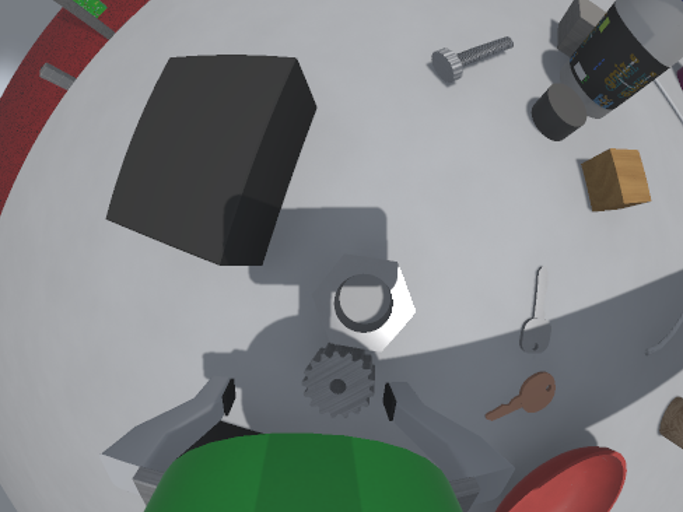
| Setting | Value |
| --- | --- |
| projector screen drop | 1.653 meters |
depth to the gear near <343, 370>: 0.12 meters
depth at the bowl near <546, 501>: 0.118 meters
